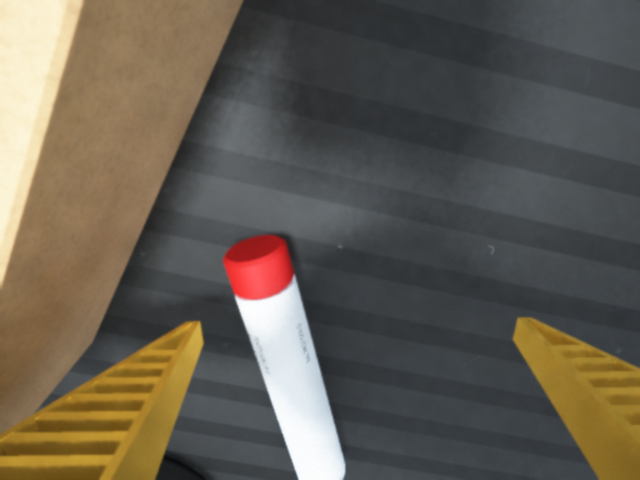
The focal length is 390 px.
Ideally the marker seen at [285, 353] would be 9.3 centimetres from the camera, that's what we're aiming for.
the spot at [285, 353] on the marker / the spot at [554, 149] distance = 8.9 centimetres
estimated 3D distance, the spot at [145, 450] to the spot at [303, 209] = 6.6 centimetres
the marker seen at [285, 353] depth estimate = 10.9 centimetres
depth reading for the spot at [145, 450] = 7.1 centimetres
